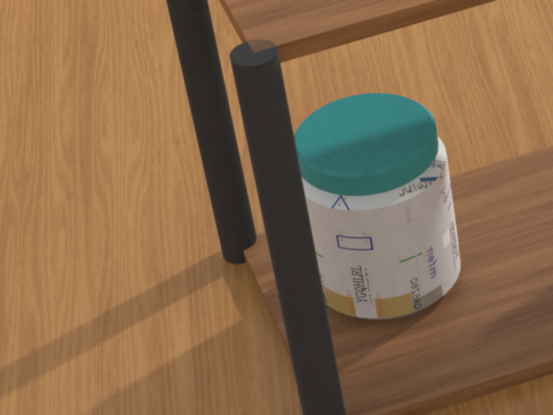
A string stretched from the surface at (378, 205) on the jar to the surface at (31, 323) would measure 22.6 centimeters.
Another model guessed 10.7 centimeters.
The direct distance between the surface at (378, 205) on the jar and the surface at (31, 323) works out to 22.6 centimeters.
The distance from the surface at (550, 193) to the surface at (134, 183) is 25.4 centimeters.
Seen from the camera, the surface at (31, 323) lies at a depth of 111.2 centimeters.
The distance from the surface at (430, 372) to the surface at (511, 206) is 14.1 centimeters.
